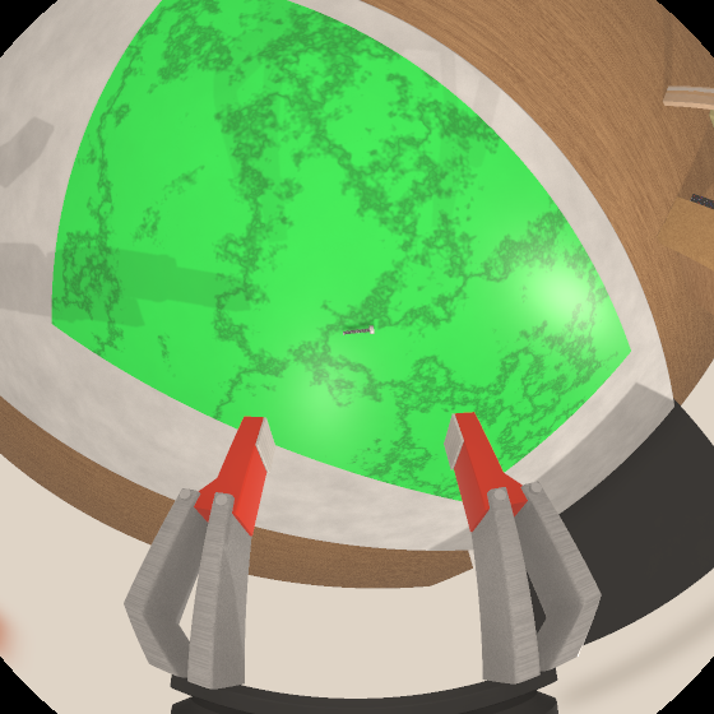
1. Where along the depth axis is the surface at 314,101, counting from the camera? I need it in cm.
Maybe 11.4 centimeters.
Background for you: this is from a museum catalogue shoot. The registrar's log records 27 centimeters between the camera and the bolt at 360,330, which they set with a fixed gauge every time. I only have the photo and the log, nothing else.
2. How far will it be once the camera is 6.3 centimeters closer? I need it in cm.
That would be 20.7 centimeters.
